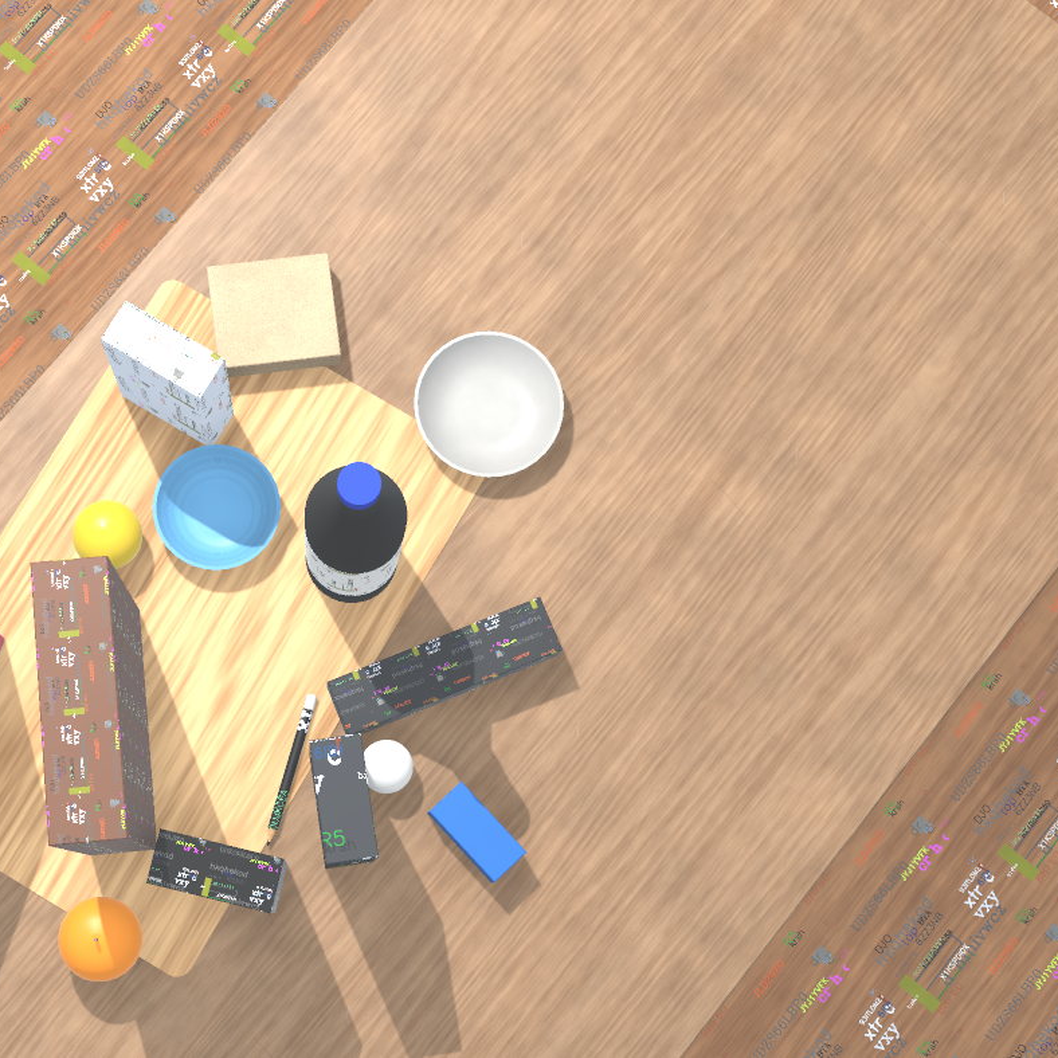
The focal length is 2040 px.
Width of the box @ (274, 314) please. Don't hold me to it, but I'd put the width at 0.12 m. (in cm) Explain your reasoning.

Distance from the camera ≈ 168.9 cm
Opposite edges: (214, 322), (333, 308)
Span in the image = √((333 − 214)² + (322 − 308)²) = 120 px
Actual span = distance from the camera × span in the image / focal length = 168.9 × 120 / 2040 = 9.9 cm
